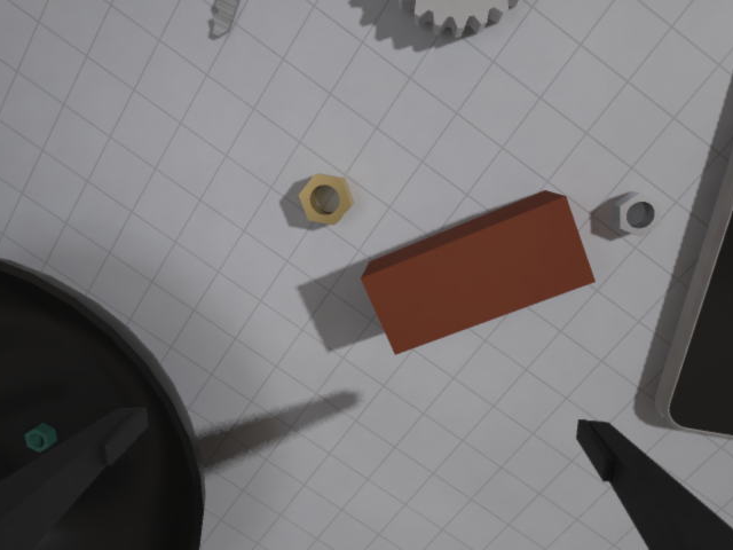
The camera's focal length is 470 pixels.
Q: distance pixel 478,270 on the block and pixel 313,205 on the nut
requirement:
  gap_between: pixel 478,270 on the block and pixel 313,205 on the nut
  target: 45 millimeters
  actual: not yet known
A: 61 millimeters.
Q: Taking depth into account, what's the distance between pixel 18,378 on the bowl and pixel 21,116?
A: 105 millimeters.
